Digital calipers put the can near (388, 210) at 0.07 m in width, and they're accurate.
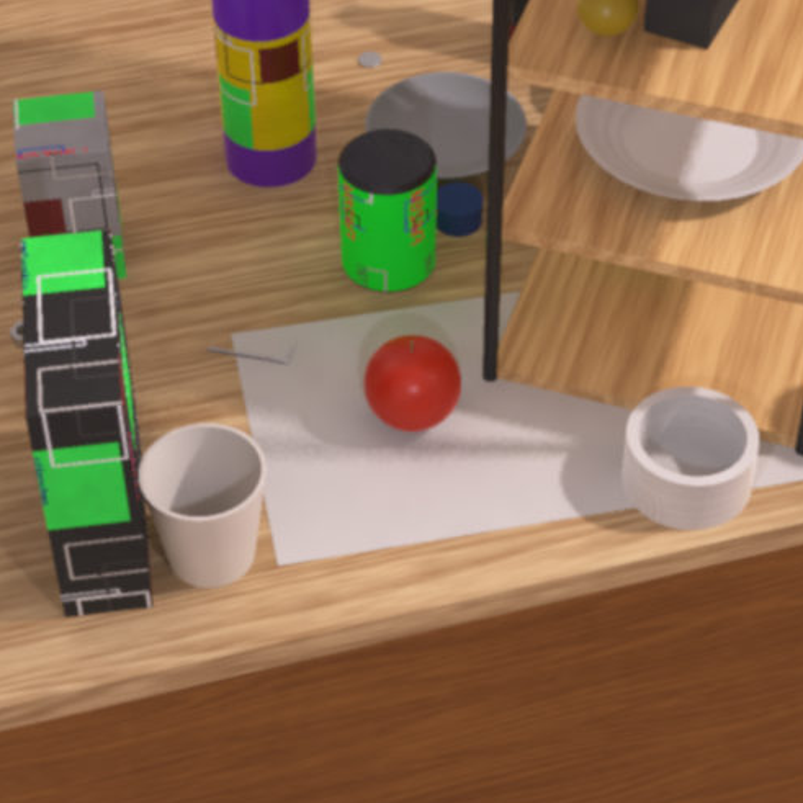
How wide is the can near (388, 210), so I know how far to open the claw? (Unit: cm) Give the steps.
Real size = 7.0 cm (from the question)
There's nothing to calculate: the width is 7.0 cm.
